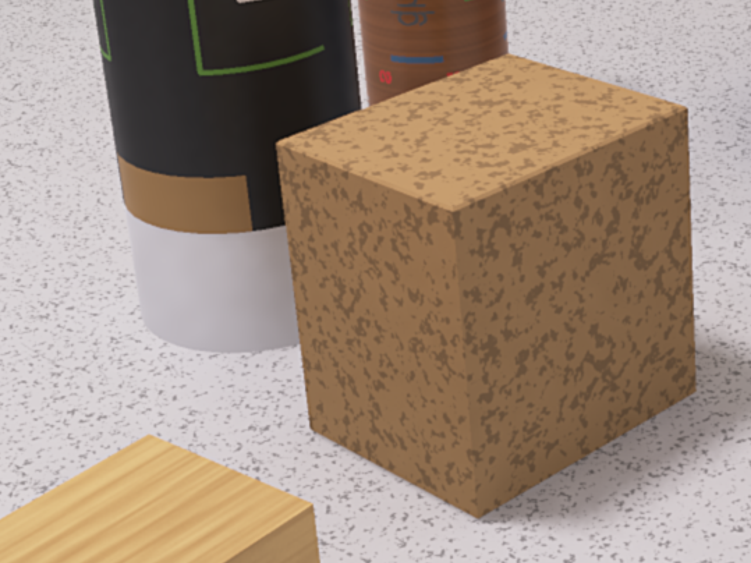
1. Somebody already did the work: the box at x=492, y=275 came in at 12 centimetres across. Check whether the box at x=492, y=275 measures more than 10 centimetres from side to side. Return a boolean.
true
